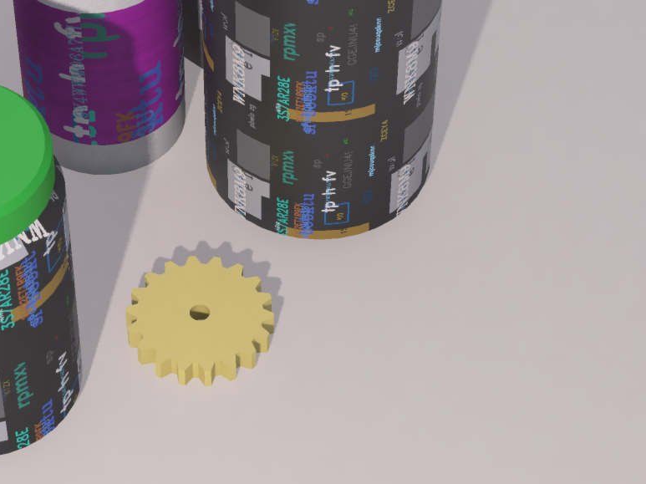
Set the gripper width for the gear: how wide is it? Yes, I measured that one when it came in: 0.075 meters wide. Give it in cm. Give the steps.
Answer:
Physical size ~ 7.5 cm, as given
There's nothing to calculate: the width is 7.5 cm.
